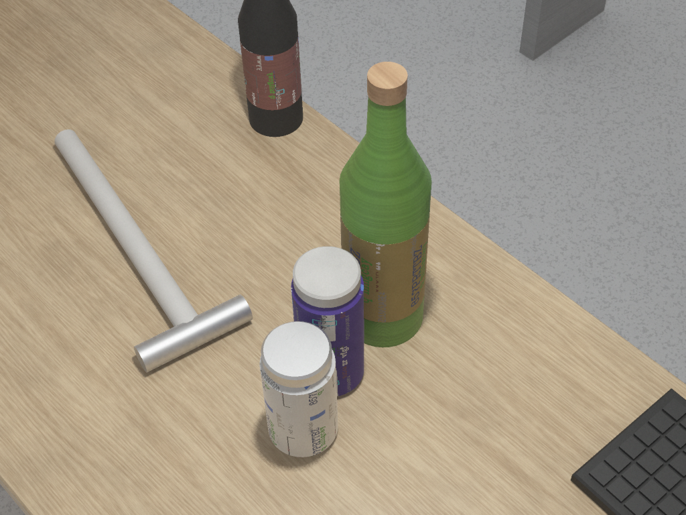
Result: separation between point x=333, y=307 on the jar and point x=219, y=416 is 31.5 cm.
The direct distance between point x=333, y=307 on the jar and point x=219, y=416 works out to 31.5 cm.
